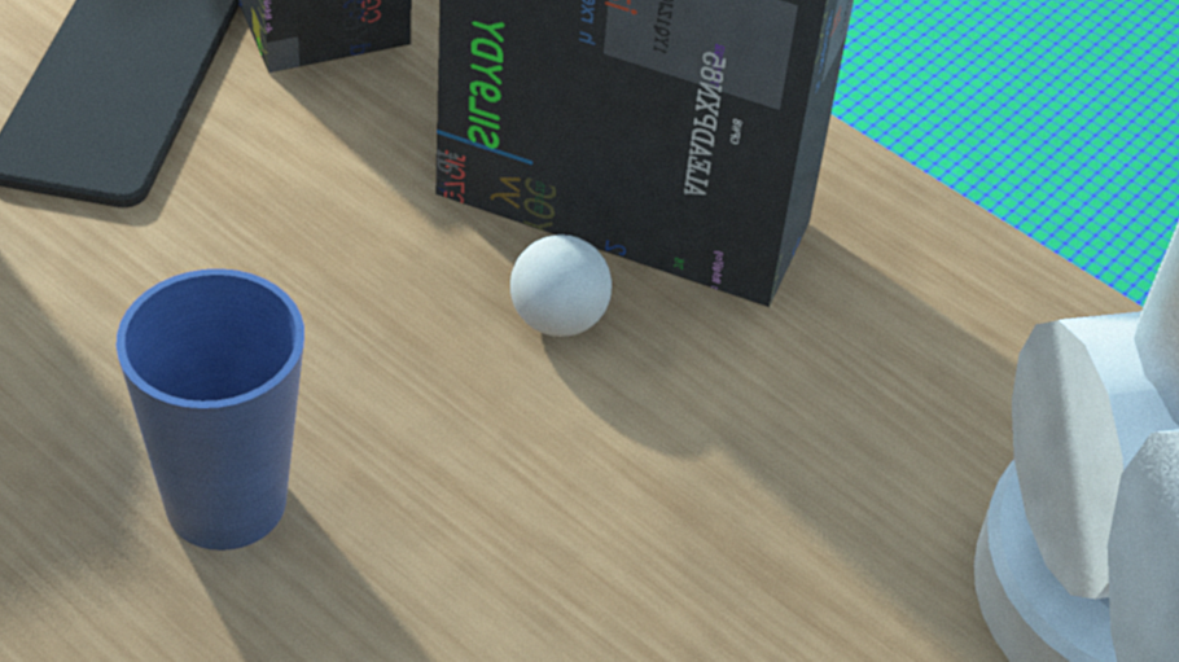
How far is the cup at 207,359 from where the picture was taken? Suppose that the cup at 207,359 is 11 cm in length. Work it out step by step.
True span: about 11.0 cm (as stated)
Edges: (190, 272), (269, 531)
Span in pixels = sqrt((269 - 190)^2 + (531 - 272)^2) = 271 px
Focal length: about 2110 px
Depth = focal length * true span / span in pixels = 2110 * 11.0 / 271 = 85.6 cm
